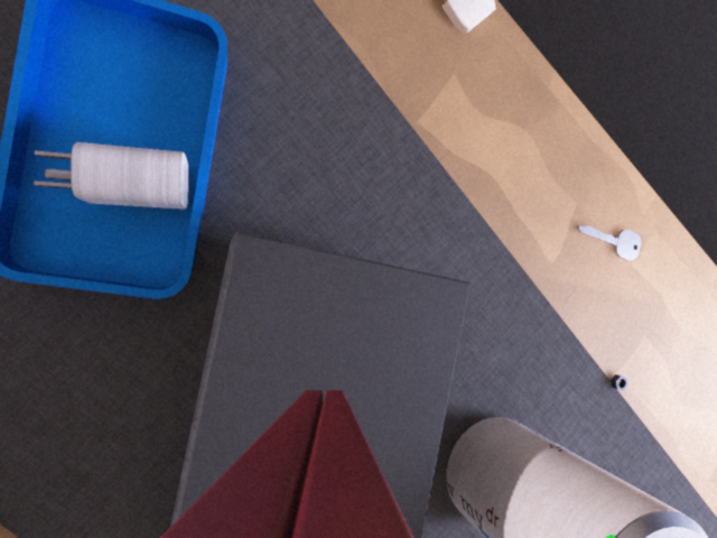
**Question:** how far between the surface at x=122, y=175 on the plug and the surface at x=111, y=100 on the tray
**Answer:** Approximately 0.057 m.

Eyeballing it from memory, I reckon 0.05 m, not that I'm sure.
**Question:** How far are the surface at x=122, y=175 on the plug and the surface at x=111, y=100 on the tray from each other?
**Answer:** They're about 0.057 m apart.

